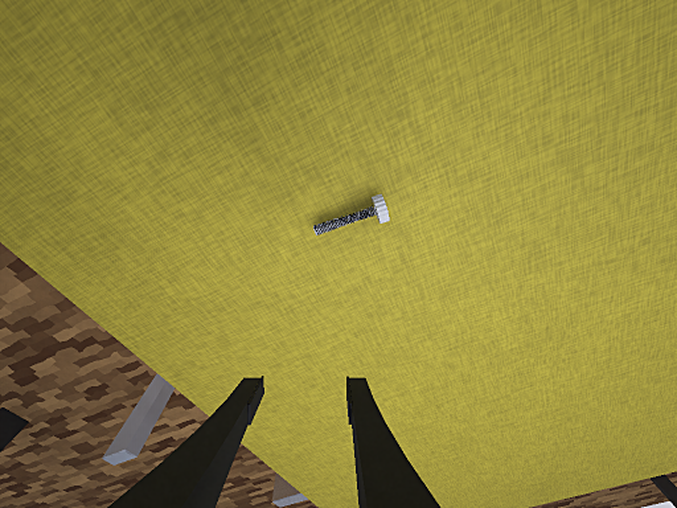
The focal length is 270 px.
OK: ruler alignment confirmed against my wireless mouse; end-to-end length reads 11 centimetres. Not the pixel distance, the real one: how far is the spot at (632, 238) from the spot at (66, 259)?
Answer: around 43.9 centimetres
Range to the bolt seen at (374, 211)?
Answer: around 18 centimetres
